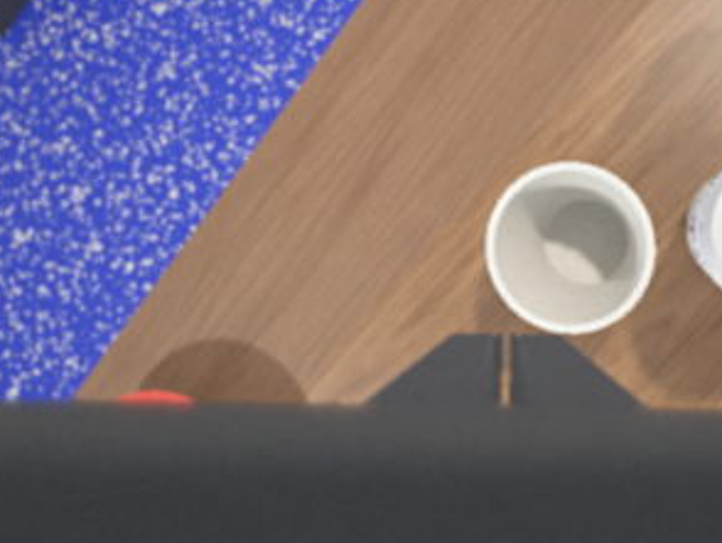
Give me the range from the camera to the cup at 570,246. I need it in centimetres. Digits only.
36.6
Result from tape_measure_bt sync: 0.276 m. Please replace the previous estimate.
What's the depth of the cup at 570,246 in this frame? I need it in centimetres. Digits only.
27.6
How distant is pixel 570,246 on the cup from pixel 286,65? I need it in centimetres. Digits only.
71.1
